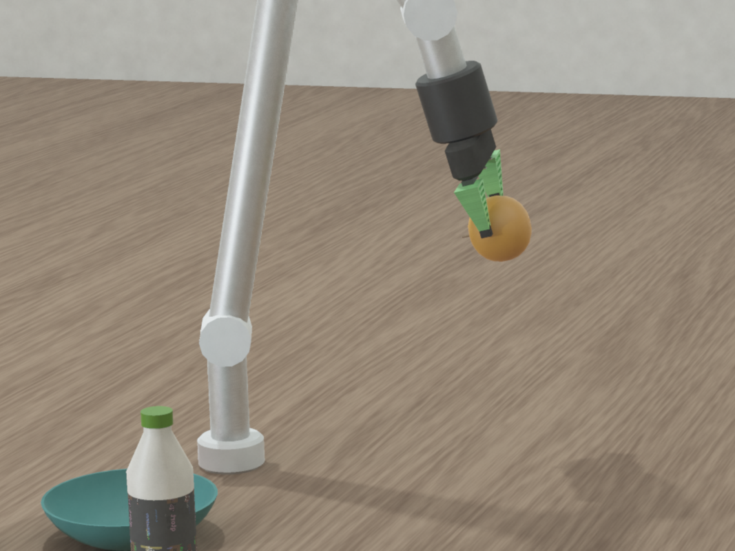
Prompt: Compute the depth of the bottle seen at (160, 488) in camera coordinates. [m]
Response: about 2.01 meters

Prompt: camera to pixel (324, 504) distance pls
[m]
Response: about 2.33 meters

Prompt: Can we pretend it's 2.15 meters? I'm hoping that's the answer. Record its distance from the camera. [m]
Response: about 2.33 meters

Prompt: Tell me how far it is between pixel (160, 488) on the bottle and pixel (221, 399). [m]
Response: about 0.42 meters

